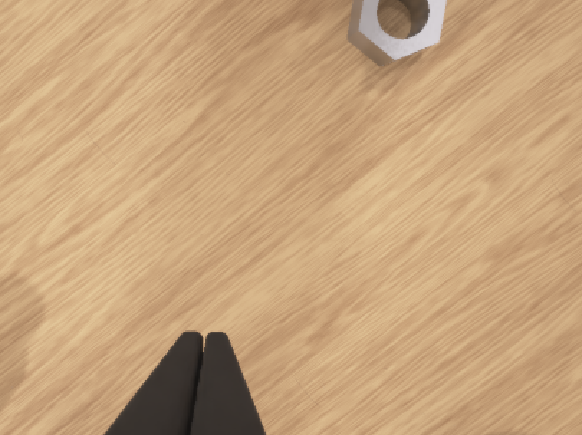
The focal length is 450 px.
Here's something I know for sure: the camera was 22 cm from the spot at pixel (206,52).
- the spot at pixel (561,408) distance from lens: 28.4 cm
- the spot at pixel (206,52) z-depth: 22 cm
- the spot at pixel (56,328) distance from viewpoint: 23.2 cm
